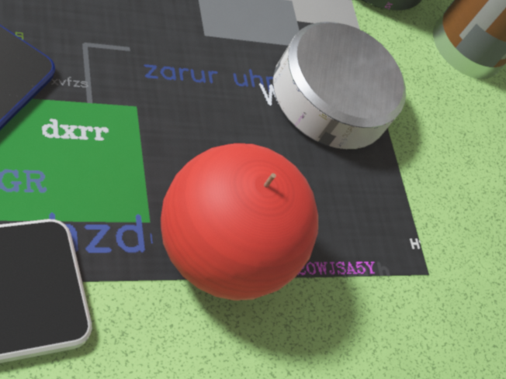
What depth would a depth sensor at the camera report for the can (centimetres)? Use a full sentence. The camera depth at the can is 54.3 cm.
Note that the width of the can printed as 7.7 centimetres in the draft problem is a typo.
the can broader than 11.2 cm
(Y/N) N
